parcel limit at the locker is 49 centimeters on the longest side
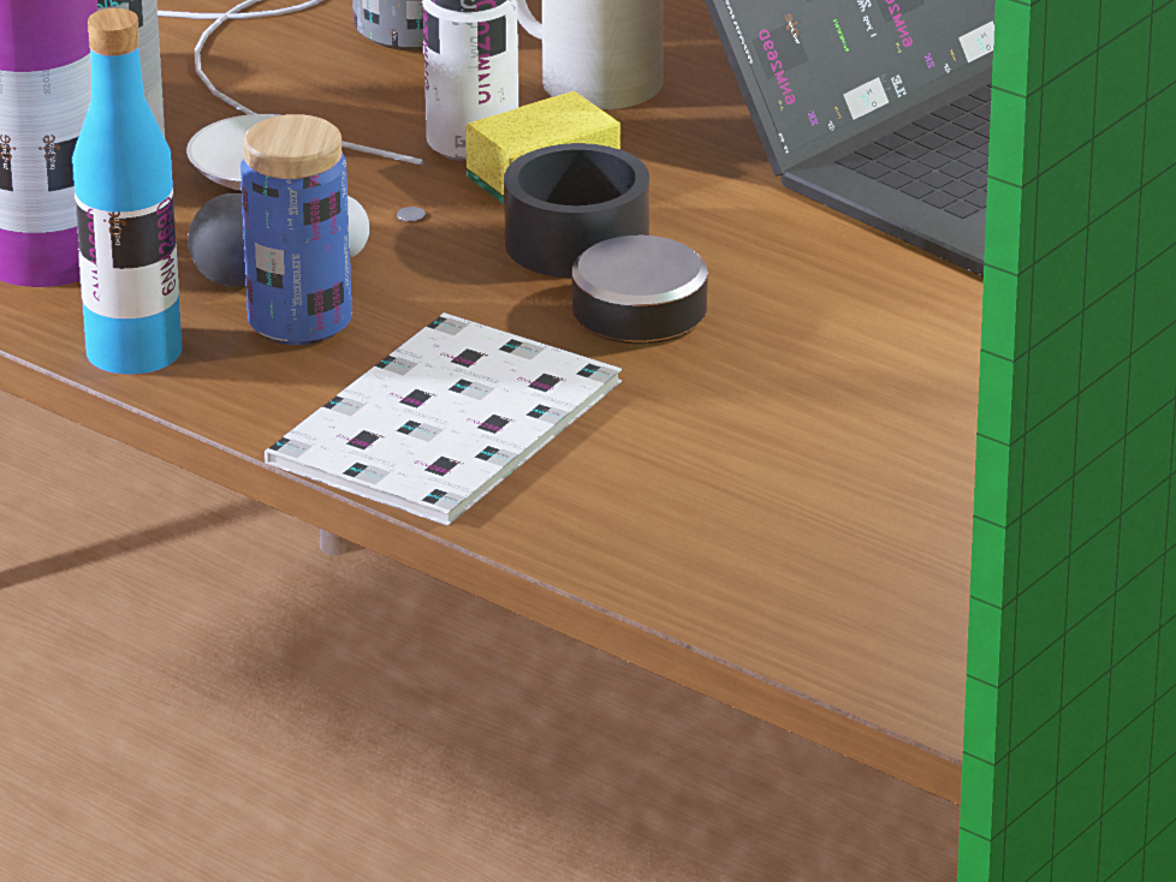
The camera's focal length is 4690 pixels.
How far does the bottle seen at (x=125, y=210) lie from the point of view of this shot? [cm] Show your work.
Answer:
Actual size ≈ 23.6 cm
Endpoints: (111, 8), (136, 373)
Size in the image = sqrt((136 - 111)^2 + (373 - 8)^2) = 366 px
Depth = focal length * actual size / size in the image = 4690 * 23.6 / 366 = 302.4 cm
